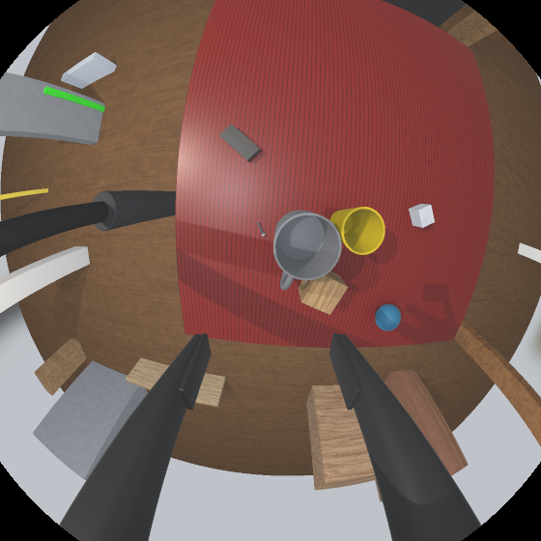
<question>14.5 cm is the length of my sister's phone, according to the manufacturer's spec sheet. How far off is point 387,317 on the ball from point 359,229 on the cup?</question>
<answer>18.3 cm</answer>
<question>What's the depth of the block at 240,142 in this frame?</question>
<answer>29.3 cm</answer>
